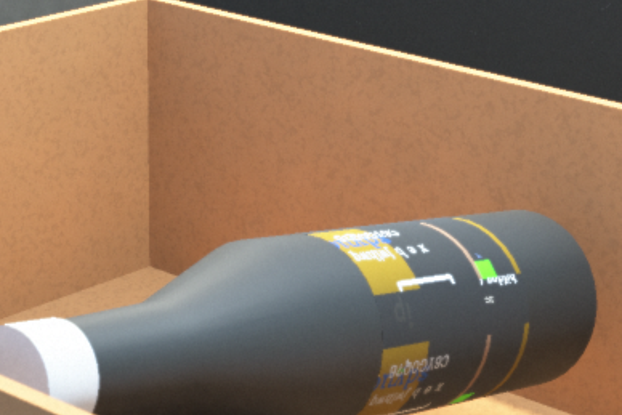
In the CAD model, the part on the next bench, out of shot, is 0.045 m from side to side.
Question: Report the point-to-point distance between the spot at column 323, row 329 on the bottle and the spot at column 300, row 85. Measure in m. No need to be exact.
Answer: 0.23 m

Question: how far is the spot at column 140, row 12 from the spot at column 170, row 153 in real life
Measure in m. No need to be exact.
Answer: 0.06 m

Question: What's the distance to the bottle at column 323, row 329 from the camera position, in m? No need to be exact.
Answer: 0.57 m

